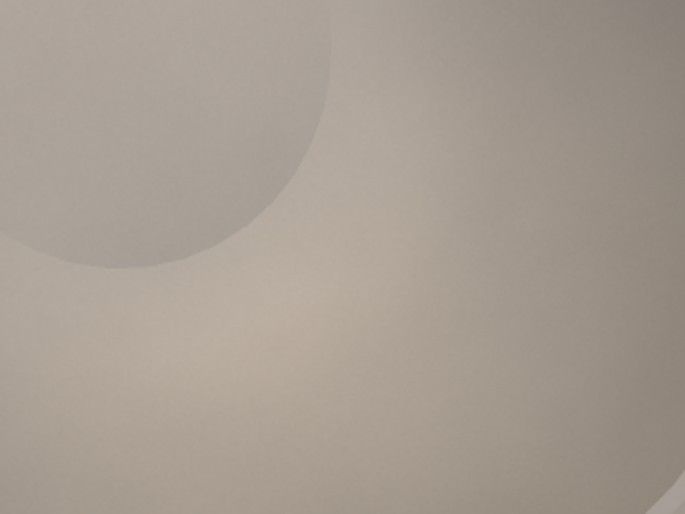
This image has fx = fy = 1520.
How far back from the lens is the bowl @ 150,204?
245mm
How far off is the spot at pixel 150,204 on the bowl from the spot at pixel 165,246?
7mm
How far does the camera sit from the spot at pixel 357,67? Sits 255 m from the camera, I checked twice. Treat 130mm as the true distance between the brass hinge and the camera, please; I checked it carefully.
Roughly 255mm. The 255 m figure must have the wrong number or unit.
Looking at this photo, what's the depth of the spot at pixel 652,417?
219mm
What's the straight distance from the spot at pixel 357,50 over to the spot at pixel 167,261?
47mm
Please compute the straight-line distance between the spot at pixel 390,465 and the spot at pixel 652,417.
41mm
